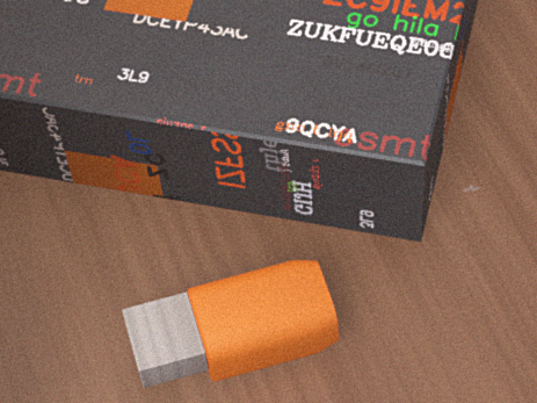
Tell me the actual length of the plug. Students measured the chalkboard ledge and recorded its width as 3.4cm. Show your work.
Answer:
Distance from the camera ≈ 37.9 cm
Edges: (133, 354), (330, 299)
Span in the image = √((330 - 133)² + (354 - 299)²) = 205 px
Focal length ≈ 1490 px
Real span = distance from the camera × span in the image / focal length = 37.9 × 205 / 1490 = 5.2 cm
